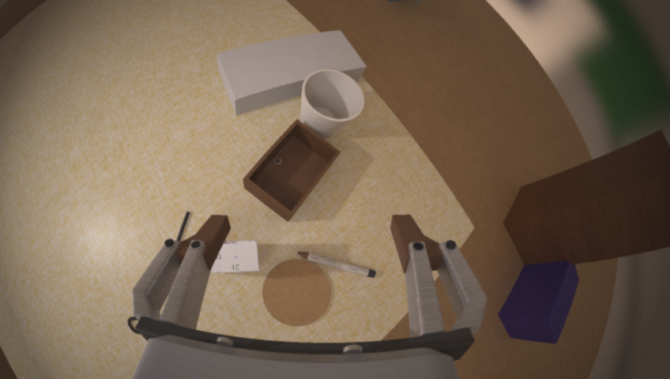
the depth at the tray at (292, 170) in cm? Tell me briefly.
Maybe 34 cm.

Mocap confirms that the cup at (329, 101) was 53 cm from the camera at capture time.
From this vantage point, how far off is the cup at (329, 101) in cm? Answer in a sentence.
That's 53 cm.

